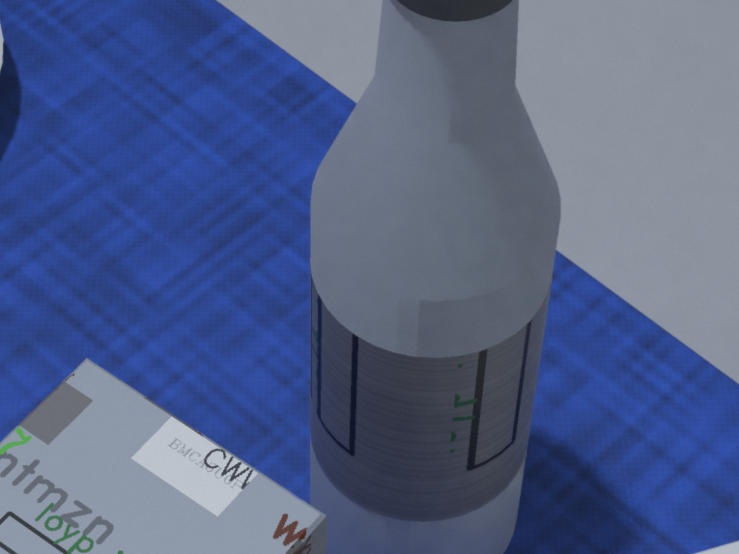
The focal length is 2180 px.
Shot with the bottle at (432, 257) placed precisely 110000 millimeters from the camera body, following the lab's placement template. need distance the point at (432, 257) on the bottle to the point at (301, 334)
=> 175 millimeters
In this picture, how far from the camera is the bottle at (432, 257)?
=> 110000 millimeters can't be right. It looks like about 496 millimeters.
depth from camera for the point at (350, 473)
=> 574 millimeters
